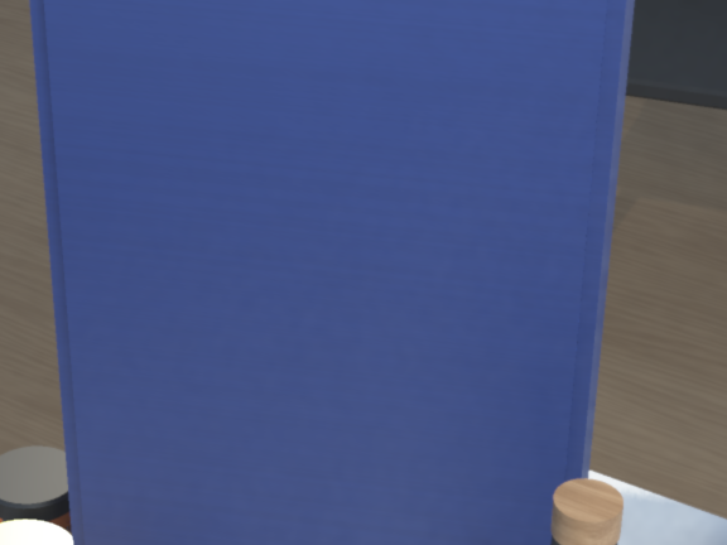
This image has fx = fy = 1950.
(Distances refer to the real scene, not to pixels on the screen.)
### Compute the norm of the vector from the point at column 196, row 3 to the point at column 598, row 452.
208.3 centimeters.

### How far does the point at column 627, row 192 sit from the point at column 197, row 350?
264.5 centimeters.

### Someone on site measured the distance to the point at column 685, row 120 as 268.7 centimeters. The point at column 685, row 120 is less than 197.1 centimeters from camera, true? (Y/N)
N.

